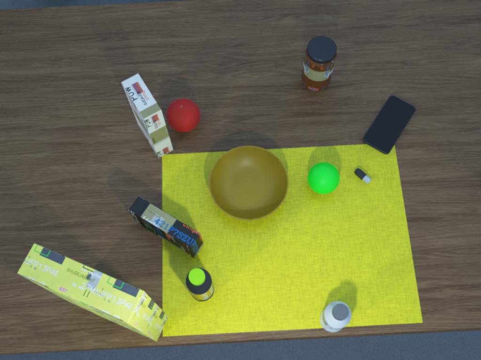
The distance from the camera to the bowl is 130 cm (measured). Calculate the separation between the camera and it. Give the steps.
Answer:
Depth ≈ 130.0 cm (from the question)
No estimate is needed, so the answer is 130.0 cm.
